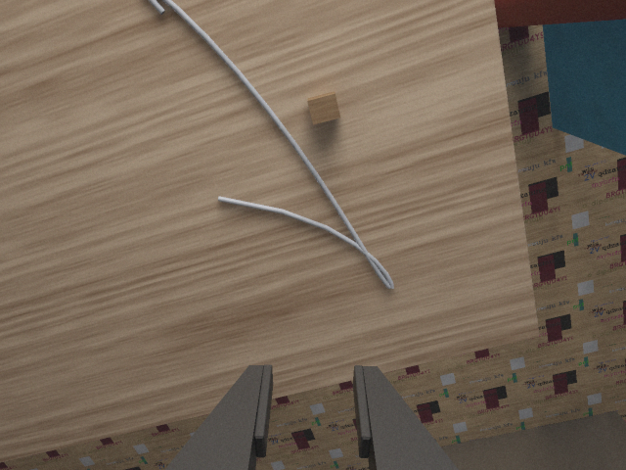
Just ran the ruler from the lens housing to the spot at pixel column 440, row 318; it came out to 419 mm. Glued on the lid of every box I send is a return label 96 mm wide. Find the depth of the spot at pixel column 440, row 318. 419 mm
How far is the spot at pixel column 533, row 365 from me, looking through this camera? 1243 mm
